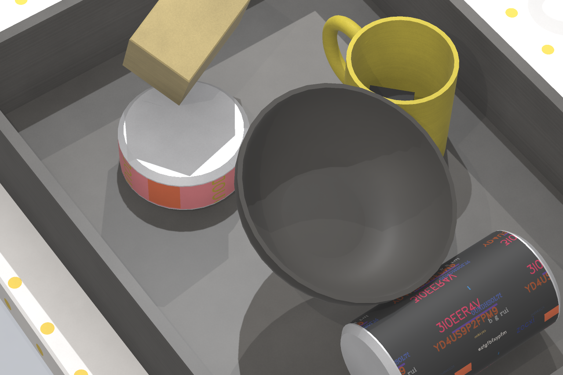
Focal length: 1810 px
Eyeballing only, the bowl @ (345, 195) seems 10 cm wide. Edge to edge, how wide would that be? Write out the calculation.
Distance ≈ 106.0 cm
Edges: (260, 112), (428, 279)
Size in pixels = sqrt((428 - 260)^2 + (279 - 112)^2) = 237 px
Real size = distance * size in pixels / focal length = 106.0 * 237 / 1810 = 13.9 cm
